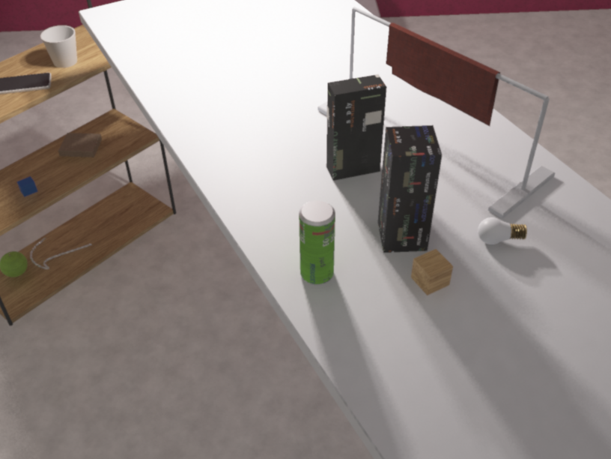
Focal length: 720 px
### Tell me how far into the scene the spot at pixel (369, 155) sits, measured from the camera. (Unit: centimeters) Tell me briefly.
Approximately 127.7 centimetres.

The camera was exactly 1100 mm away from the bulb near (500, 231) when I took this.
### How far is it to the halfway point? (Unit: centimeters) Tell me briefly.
That would be 55 centimetres.

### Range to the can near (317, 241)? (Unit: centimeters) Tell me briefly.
100.3 centimetres from the camera.

